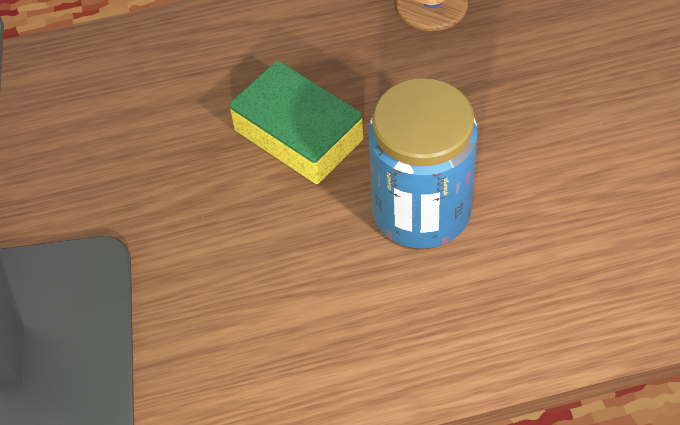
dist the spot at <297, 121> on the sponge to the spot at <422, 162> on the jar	18.1 centimetres
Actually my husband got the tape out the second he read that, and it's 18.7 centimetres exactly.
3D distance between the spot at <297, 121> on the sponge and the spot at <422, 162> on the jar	18.7 centimetres
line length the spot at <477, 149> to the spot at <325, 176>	14.8 centimetres
